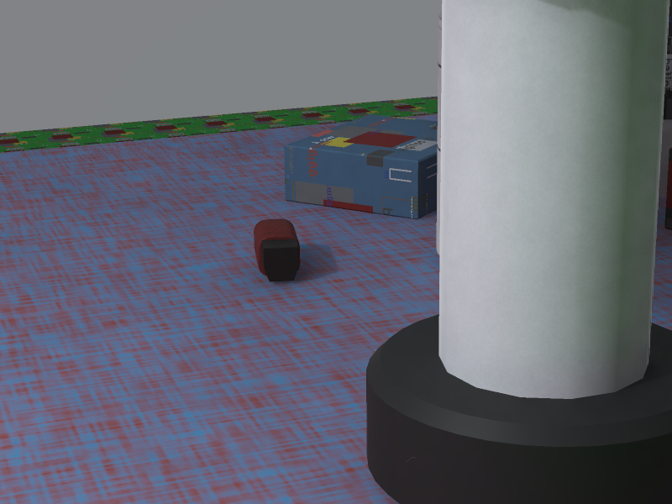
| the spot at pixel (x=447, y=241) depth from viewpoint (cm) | 38 |
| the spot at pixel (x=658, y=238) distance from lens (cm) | 63 |
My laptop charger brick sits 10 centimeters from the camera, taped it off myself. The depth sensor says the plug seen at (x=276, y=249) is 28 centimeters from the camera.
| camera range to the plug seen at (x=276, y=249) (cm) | 28 |
